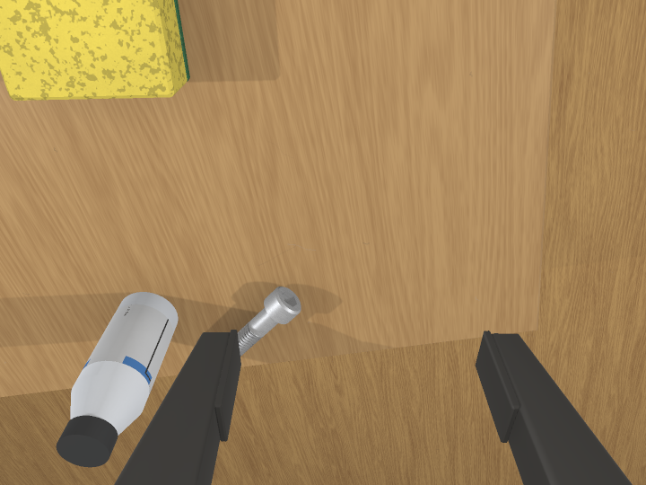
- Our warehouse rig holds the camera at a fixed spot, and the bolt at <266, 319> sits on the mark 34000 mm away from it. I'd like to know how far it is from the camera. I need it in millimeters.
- That 34000 mm doesn't fit this picture. I'd estimate 360 mm.
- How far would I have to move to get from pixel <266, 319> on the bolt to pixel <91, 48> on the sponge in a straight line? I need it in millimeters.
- 205 mm
